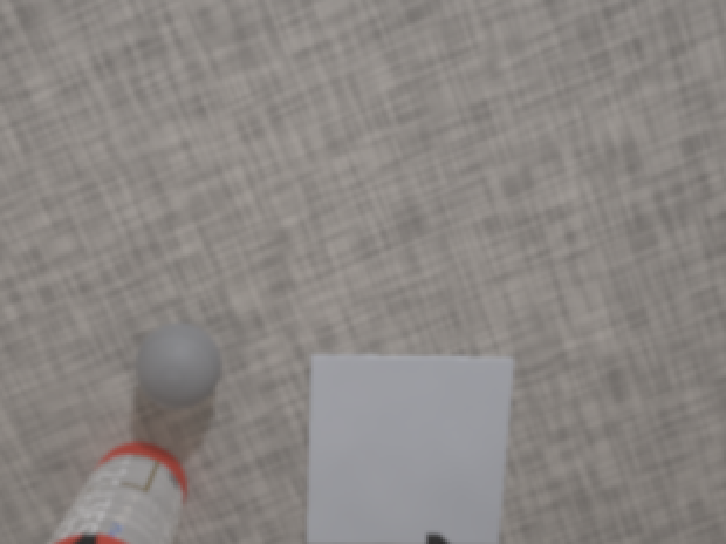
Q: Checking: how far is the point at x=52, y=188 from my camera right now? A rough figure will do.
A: Somewhere near 0.27 meters.
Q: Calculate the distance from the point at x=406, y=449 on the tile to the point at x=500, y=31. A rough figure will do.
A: Estimated: 0.2 meters.
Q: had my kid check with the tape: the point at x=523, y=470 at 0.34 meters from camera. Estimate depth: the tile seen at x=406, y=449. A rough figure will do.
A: The camera is 0.32 meters from the tile seen at x=406, y=449.
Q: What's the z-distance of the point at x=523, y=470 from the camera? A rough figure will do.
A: 0.34 meters, going by the figure you gave.
